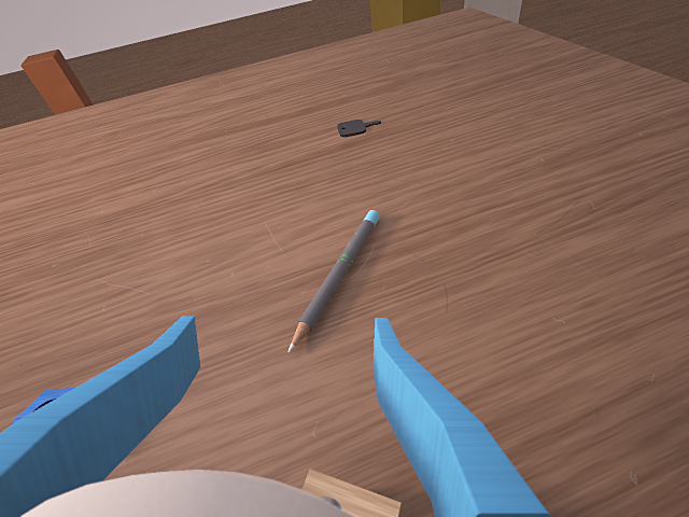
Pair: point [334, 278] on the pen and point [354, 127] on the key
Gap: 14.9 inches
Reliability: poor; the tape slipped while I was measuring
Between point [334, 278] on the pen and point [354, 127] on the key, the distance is 8.4 inches.
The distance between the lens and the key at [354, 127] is 15.6 inches.
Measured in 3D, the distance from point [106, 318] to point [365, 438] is 7.7 inches.
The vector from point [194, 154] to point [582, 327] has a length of 15.2 inches.
